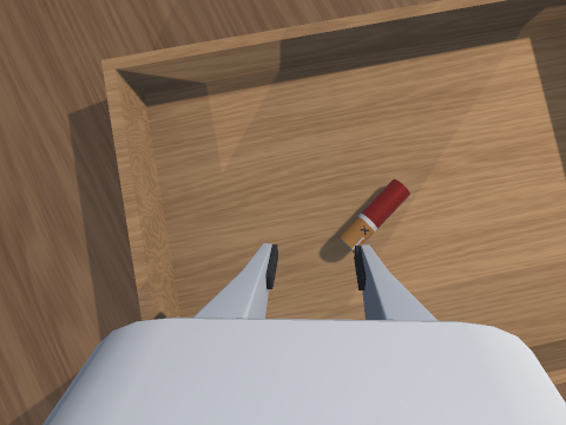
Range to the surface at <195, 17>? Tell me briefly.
Maybe 220 mm.
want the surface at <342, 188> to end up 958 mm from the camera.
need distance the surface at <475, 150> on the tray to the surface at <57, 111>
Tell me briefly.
~274 mm
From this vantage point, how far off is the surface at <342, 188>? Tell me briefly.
199 mm, roughly.
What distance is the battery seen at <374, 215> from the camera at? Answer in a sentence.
The battery seen at <374, 215> sits about 182 mm away.
